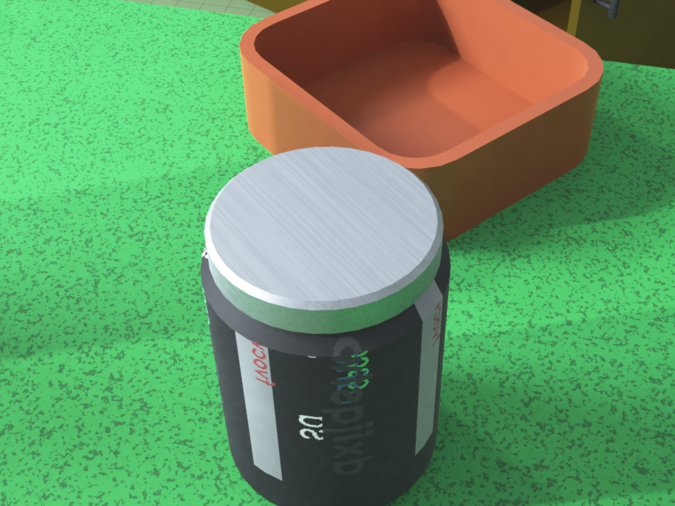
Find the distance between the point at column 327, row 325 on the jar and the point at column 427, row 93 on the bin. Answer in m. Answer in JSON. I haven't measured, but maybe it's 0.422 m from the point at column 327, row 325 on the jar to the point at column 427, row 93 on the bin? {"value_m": 0.303}
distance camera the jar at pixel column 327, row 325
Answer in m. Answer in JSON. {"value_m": 0.309}
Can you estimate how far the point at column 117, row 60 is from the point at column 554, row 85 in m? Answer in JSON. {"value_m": 0.269}
